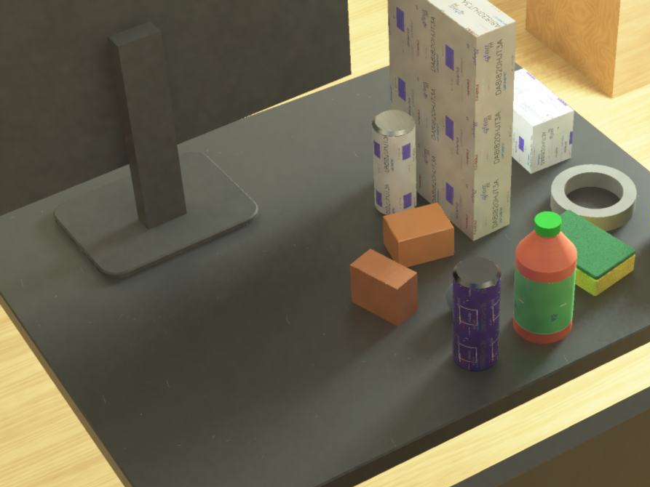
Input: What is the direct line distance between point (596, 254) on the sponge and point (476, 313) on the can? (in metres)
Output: 0.24 m
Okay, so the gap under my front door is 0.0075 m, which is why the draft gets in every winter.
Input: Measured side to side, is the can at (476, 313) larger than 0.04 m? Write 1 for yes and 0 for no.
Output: 1
